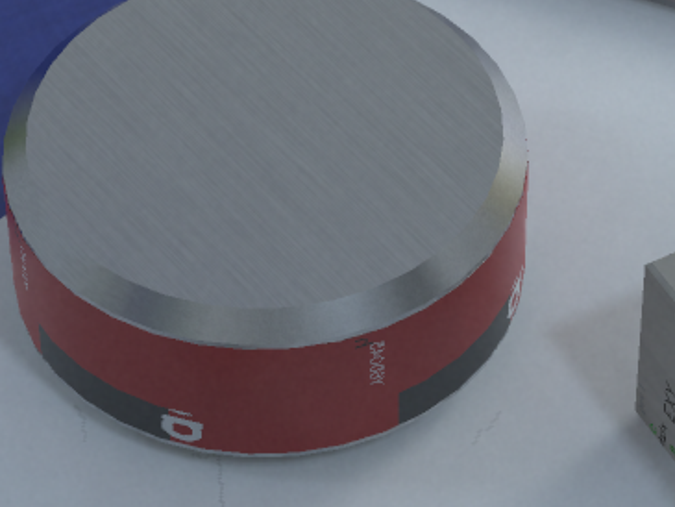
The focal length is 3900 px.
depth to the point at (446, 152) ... 624 mm.
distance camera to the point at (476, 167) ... 621 mm.
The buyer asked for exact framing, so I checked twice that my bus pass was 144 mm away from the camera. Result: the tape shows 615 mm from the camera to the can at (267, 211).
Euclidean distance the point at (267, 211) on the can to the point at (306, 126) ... 20 mm.
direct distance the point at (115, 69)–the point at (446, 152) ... 57 mm.
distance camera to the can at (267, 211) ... 615 mm.
